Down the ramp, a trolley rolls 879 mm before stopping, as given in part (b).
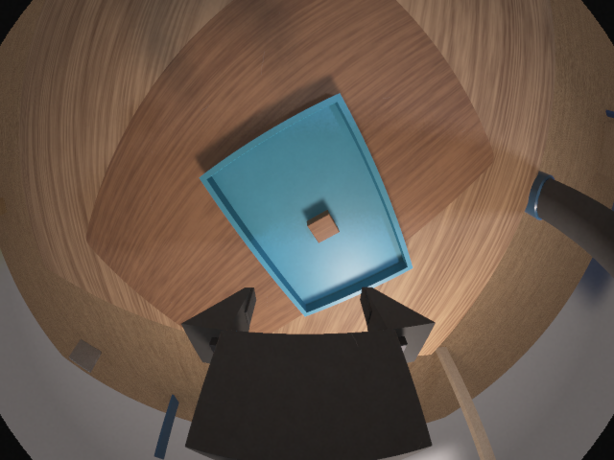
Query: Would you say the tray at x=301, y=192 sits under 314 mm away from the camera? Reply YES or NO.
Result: YES
